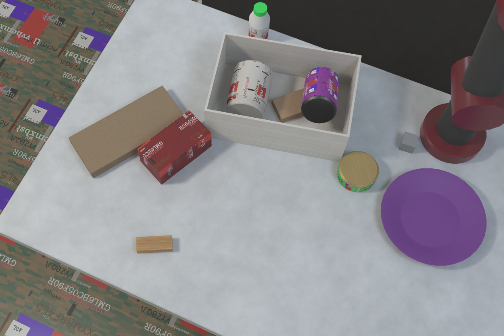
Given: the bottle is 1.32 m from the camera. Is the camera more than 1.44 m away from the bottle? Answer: no
